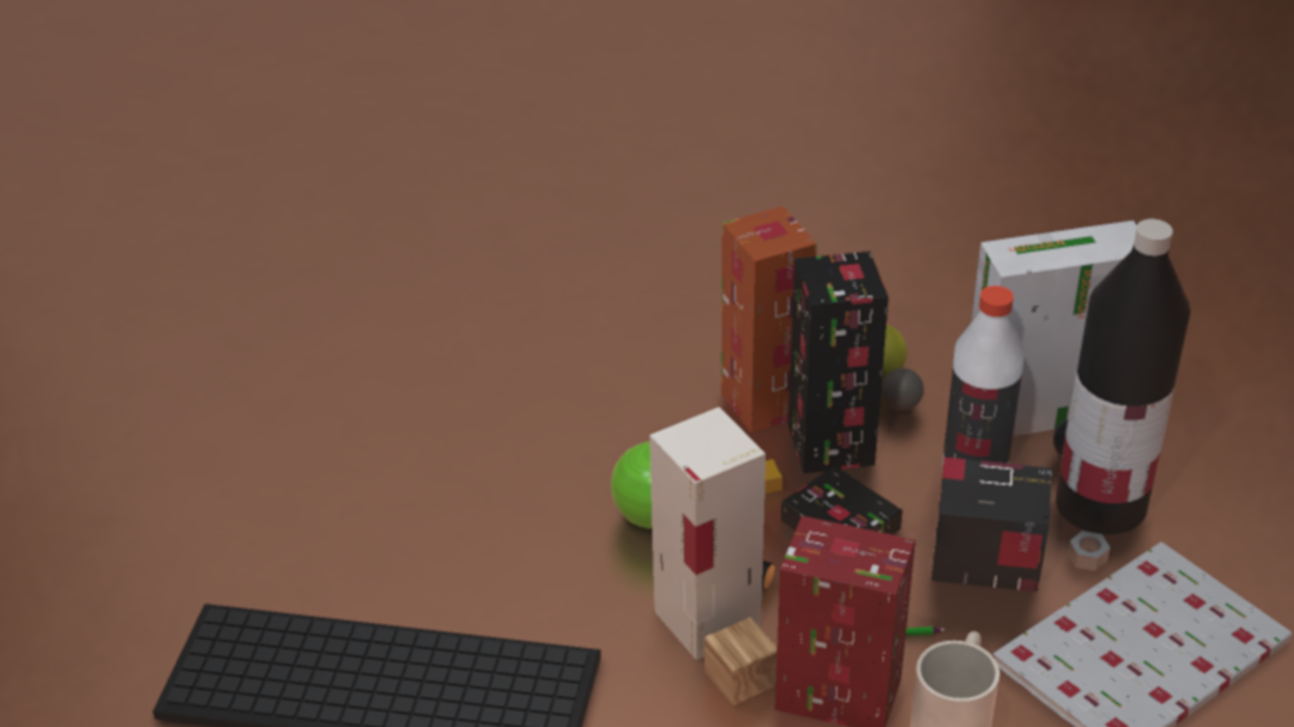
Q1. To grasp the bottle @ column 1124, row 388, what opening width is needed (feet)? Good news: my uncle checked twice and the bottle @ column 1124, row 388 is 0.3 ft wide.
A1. 0.3 ft wide.

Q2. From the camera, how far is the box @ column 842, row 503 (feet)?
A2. The depth is 6.3 ft.

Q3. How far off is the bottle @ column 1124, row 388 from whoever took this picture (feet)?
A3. 6 ft from the camera.

